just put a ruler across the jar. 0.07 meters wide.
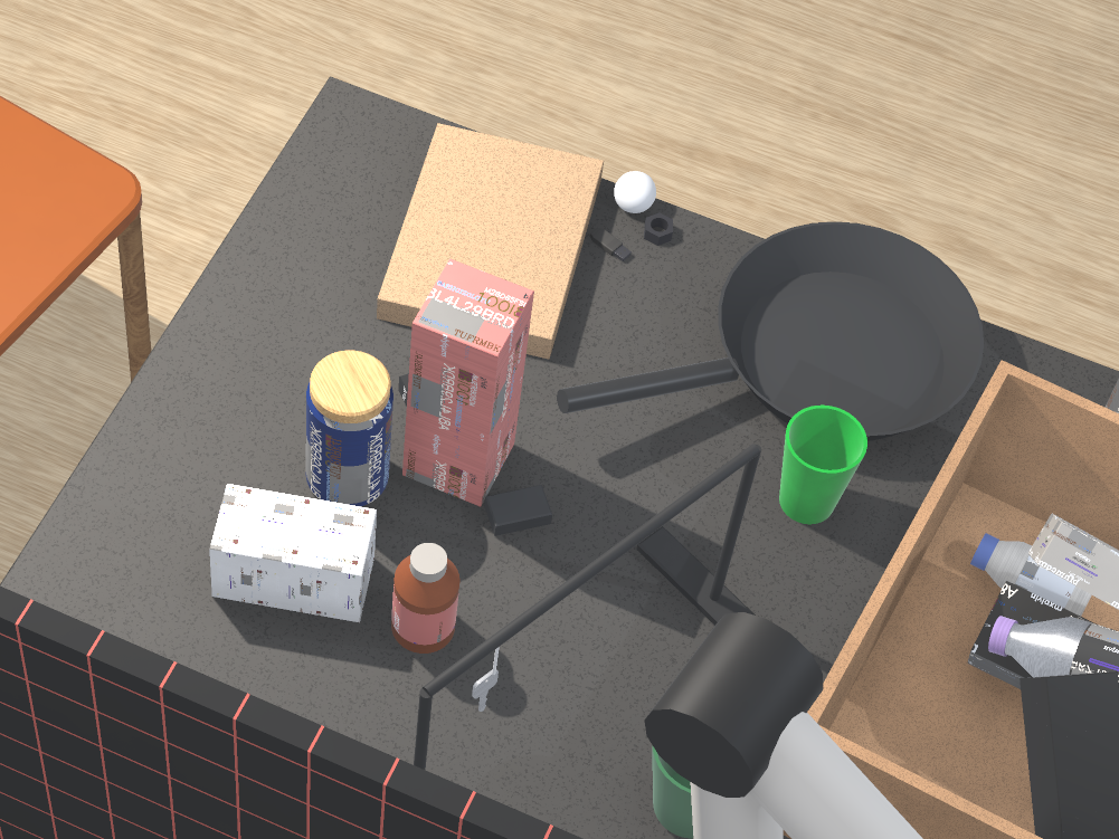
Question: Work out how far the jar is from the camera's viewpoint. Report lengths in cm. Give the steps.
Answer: Actual size ~ 7.0 cm (given)
Edge pixels: (306, 427), (390, 427)
Size in the image = 390 - 306 = 84 px
Focal length ~ 2500 px
Depth = focal length * actual size / size in the image = 2500 * 7.0 / 84 = 208.3 cm
